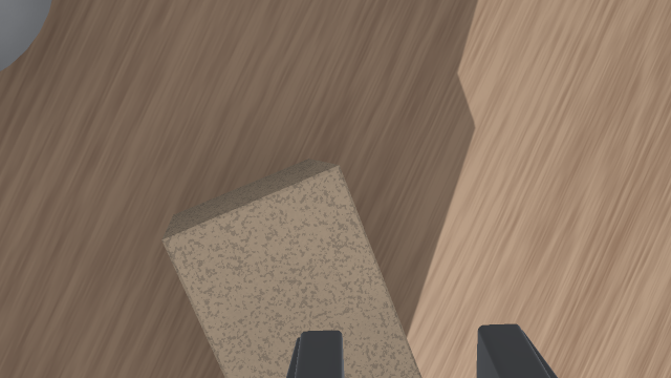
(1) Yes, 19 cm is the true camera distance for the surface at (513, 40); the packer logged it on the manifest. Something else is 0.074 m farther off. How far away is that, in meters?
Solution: That comes to 0.264 m.
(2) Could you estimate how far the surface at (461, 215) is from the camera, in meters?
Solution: The camera is separated from the surface at (461, 215) by 0.192 m.
